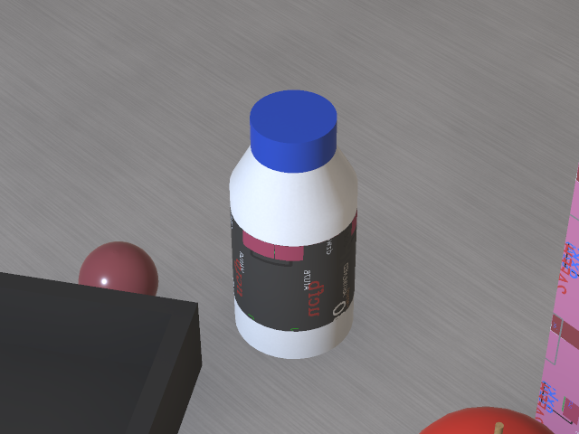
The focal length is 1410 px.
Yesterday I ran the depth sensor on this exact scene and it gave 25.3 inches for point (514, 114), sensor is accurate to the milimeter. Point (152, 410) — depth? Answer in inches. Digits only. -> 18.5
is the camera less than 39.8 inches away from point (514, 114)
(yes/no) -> yes
